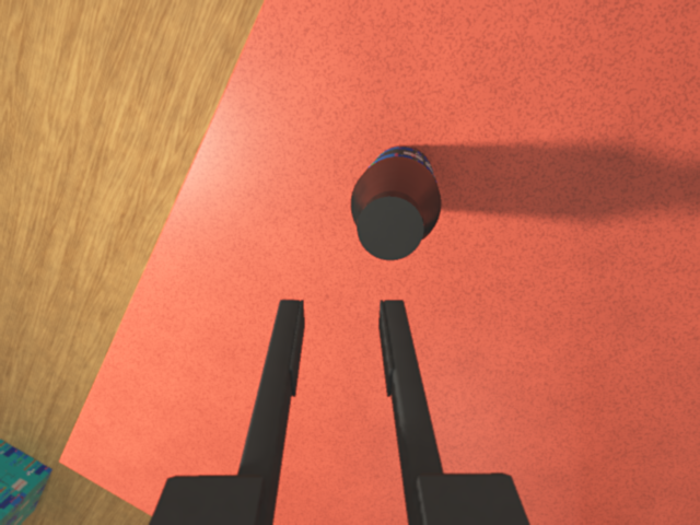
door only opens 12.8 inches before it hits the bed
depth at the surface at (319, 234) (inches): 13.1
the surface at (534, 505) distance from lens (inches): 16.3
